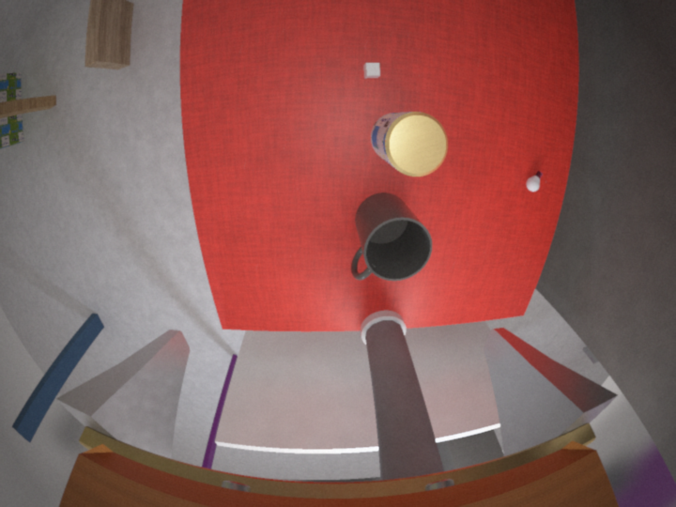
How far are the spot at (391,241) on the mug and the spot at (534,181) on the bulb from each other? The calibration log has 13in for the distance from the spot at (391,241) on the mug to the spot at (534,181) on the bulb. 13in
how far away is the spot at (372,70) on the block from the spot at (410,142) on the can 6in
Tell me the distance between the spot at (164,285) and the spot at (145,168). 34.3in
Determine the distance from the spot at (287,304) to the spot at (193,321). 68.8in
